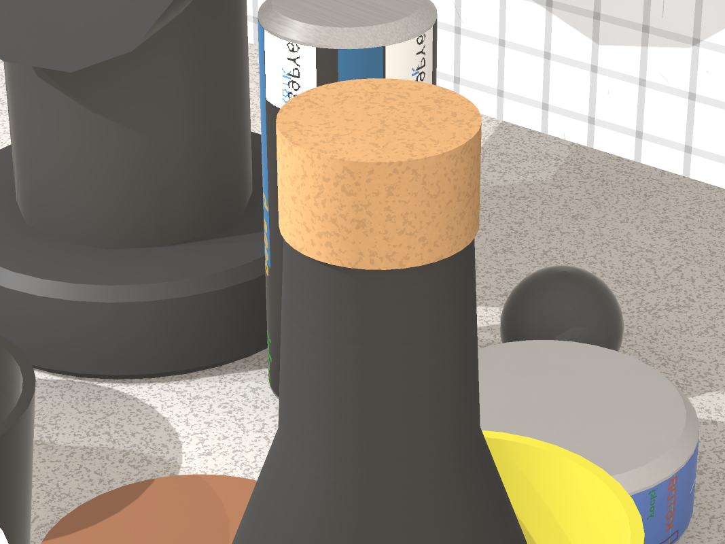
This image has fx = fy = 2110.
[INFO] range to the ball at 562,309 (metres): 0.66
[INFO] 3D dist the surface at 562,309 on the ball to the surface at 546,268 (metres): 0.02
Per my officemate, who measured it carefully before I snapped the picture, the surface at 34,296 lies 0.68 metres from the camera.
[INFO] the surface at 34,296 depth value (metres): 0.68
